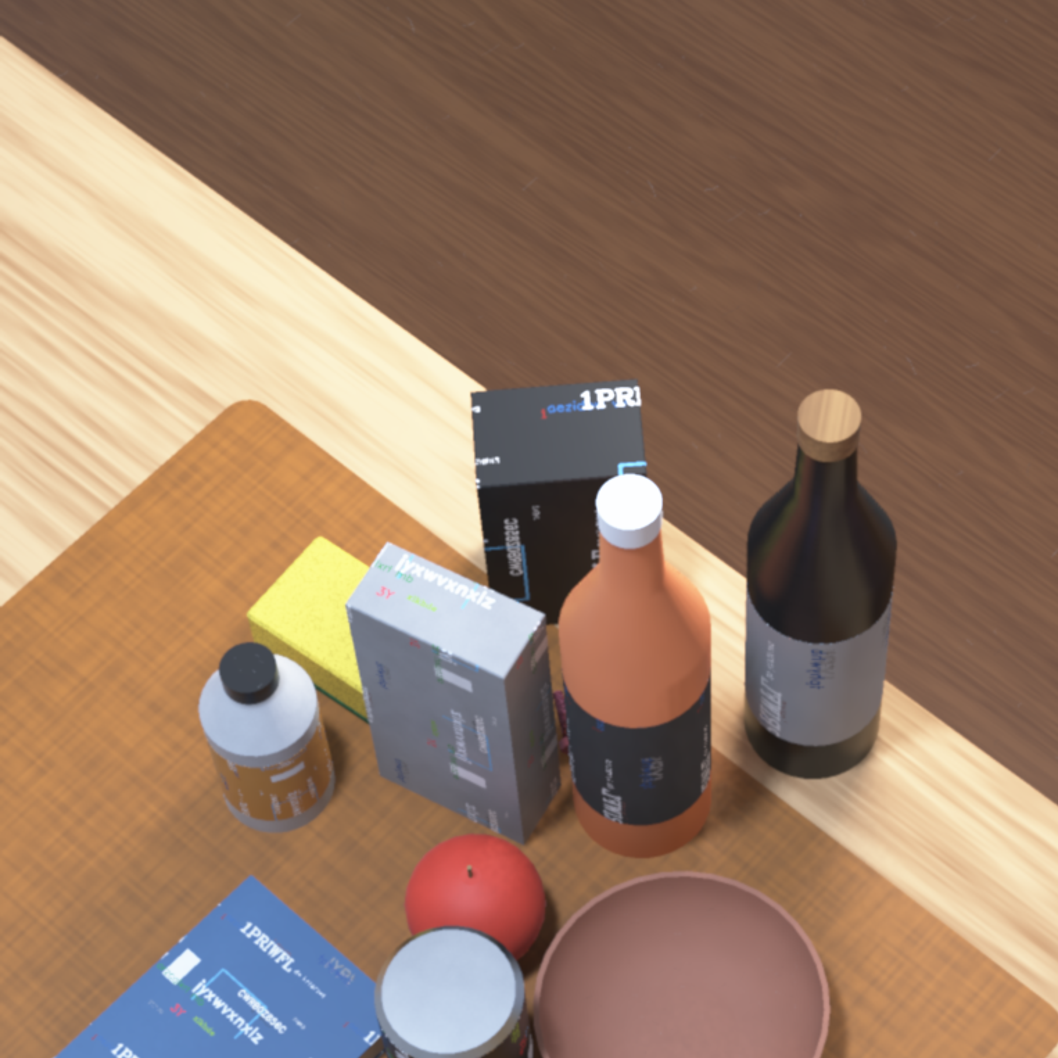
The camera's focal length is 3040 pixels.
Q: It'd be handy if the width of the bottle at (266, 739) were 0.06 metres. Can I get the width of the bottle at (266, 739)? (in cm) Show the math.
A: Depth: about 159.7 cm
Endpoints: (211, 752), (322, 721)
Size in pixels = sqrt((322 - 211)^2 + (752 - 721)^2) = 115 px
Real size = depth * size in pixels / focal length = 159.7 * 115 / 3040 = 6.0 cm
